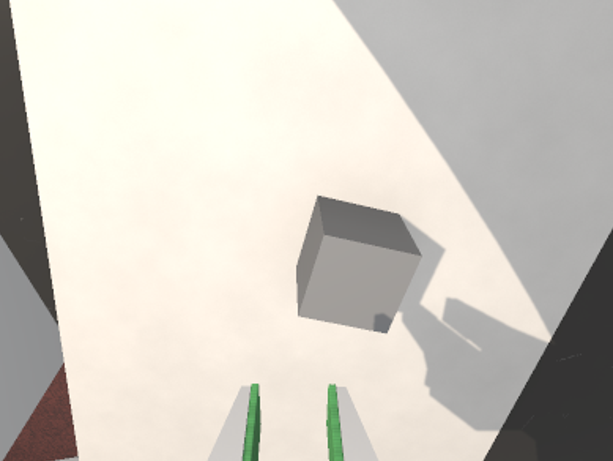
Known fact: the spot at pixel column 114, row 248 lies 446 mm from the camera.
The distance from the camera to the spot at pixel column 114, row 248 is 446 mm.
